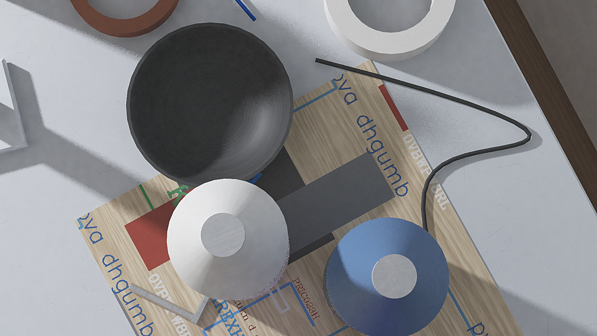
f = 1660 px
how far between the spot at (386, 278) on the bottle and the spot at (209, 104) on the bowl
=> 37 cm
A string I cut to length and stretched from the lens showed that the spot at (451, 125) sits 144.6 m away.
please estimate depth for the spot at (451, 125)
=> It looks closer to 144.6 cm, so I'd double-check that 144.6 m.
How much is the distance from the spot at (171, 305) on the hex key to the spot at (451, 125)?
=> 28.8 cm
